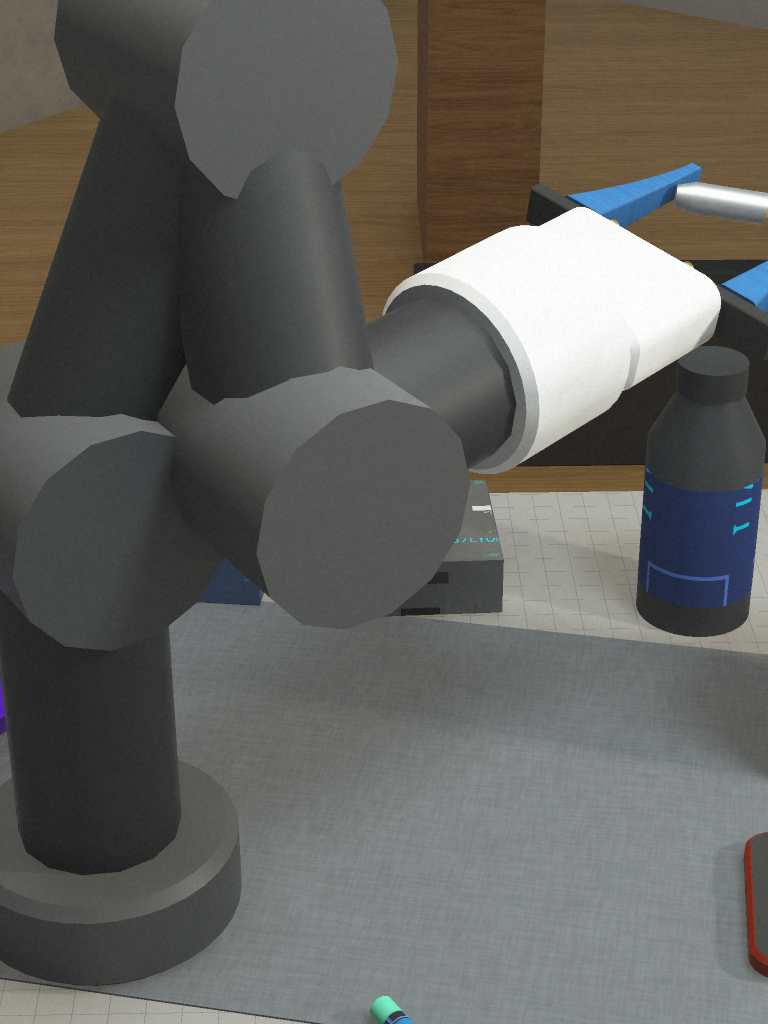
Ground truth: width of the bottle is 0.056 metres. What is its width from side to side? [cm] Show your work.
True size = 5.6 cm, as given
Answer: 5.6 cm
